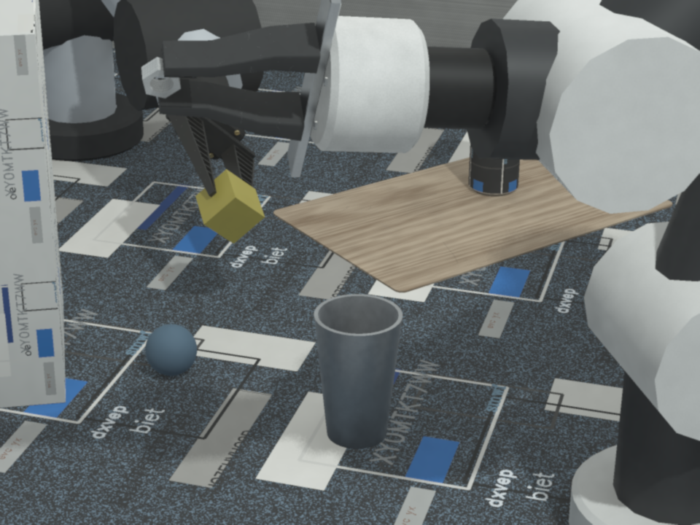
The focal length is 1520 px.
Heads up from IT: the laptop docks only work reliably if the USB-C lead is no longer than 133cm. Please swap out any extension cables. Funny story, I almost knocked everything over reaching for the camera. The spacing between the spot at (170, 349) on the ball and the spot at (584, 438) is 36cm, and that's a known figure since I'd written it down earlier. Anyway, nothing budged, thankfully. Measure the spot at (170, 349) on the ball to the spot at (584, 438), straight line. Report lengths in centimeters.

36cm

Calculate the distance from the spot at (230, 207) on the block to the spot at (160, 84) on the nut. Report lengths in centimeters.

47cm

